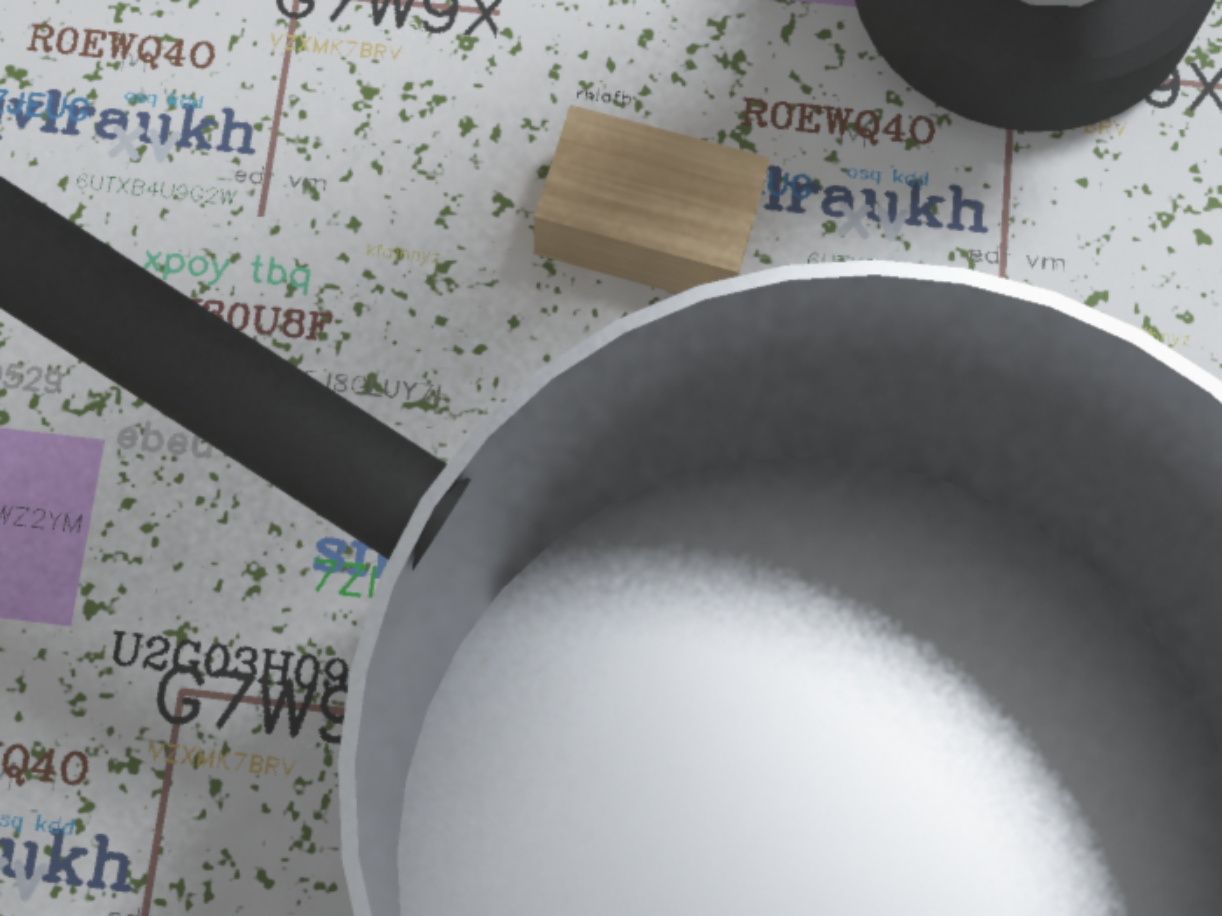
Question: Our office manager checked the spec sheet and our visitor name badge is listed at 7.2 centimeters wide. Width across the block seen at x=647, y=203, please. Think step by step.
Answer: Distance ≈ 58.7 cm
Opposite edges: (547, 177), (749, 233)
Size in the image = √((749 - 547)² + (233 - 177)²) = 210 px
Focal length ≈ 2490 px
True size = distance · size in the image / focal length = 58.7 · 210 / 2490 = 5.0 cm
